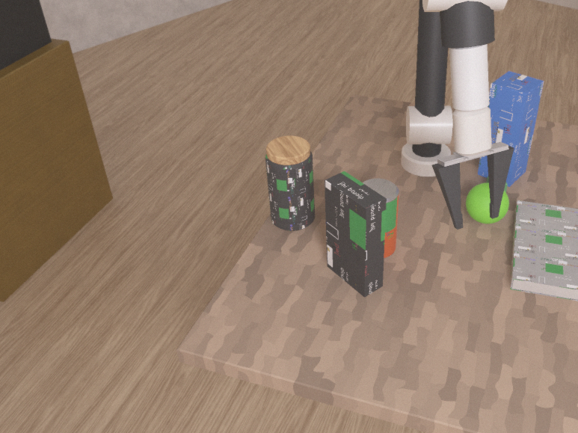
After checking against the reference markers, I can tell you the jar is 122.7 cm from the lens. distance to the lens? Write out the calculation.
Distance from the camera = 122.7 cm, as given
Answer: 122.7 cm
